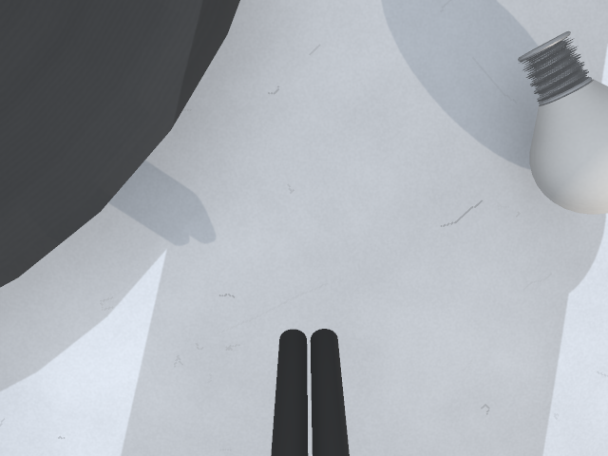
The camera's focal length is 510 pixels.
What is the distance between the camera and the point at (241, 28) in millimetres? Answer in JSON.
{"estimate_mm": 124}
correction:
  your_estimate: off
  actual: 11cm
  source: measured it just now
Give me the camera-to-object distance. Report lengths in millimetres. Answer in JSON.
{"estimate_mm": 110}
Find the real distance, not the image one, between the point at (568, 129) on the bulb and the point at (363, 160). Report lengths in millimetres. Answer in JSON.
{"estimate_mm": 41}
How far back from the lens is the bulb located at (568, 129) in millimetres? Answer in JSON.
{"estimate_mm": 96}
